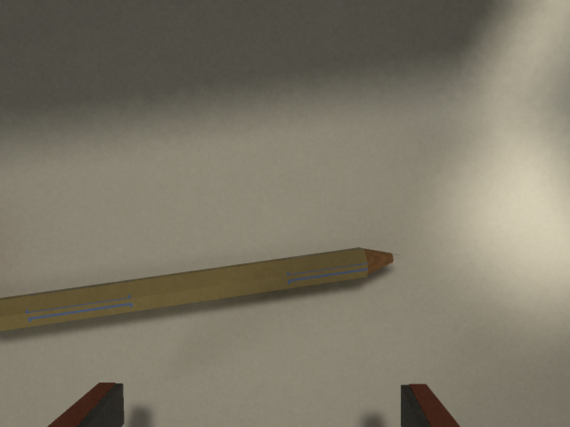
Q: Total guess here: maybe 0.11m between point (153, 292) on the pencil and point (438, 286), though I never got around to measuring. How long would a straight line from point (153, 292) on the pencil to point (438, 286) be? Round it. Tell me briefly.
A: From point (153, 292) on the pencil to point (438, 286) it is 0.09m.
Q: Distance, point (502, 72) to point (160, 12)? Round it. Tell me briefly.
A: The direct distance between point (502, 72) and point (160, 12) works out to 0.14m.
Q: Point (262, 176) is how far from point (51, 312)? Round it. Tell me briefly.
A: Going straight from point (51, 312) to point (262, 176) covers 0.08m.
